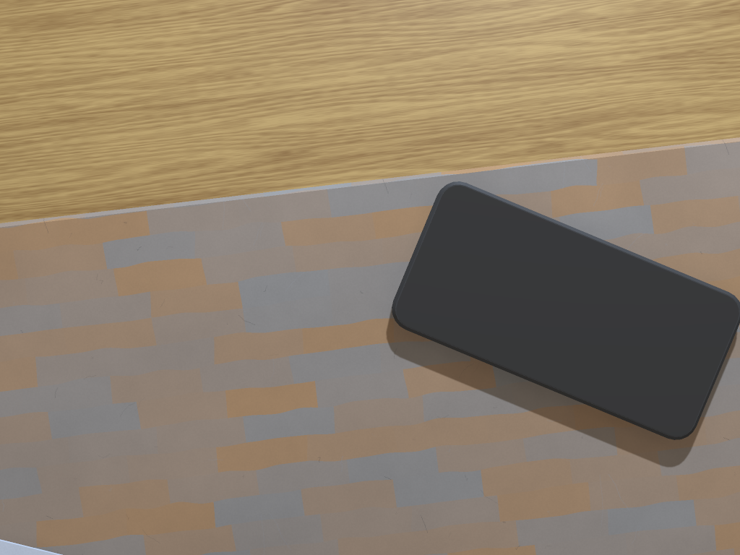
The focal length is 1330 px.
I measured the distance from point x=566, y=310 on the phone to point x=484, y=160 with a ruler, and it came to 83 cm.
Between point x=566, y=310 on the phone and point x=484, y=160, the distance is 83 cm.
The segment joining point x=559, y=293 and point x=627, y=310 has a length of 3 cm.
